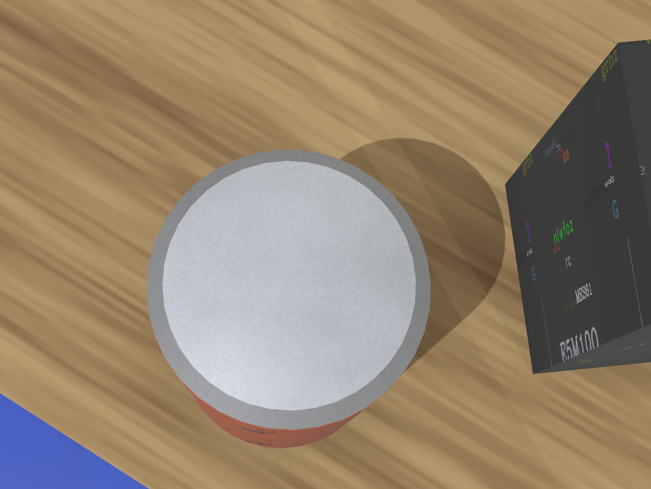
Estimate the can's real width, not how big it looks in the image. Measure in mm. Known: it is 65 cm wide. It looks closer to 65 mm, so I'd double-check that 65 cm.
